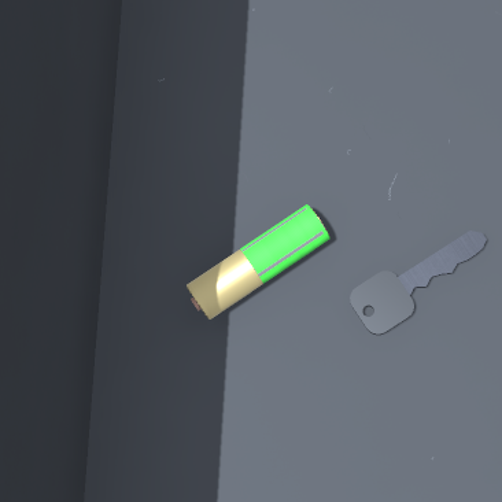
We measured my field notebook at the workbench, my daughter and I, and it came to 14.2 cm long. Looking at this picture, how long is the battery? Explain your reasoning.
Distance from the camera: about 55.9 cm
Endpoints: (195, 304), (319, 220)
Span in the image = sqrt((319 - 195)^2 + (304 - 220)^2) = 150 px
Focal length: about 1660 px
True span = distance from the camera * span in the image / focal length = 55.9 * 150 / 1660 = 5.1 cm
